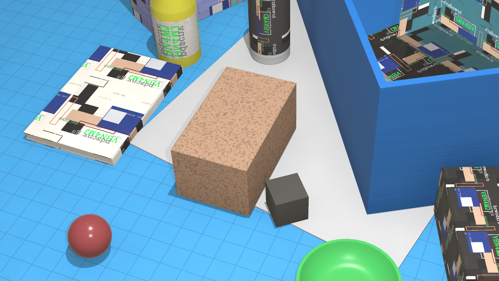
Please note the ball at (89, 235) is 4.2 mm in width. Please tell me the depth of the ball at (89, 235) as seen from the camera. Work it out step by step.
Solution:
4.2 mm can't be right, so I'll go by the picture.
Physical size ≈ 4.2 cm
Edge pixels: (67, 236), (111, 236)
Size in pixels = 111 - 67 = 44 px
Focal length ≈ 780 px
Distance from the camera = focal length · physical size / size in pixels = 780 · 4.2 / 44 = 74.5 cm
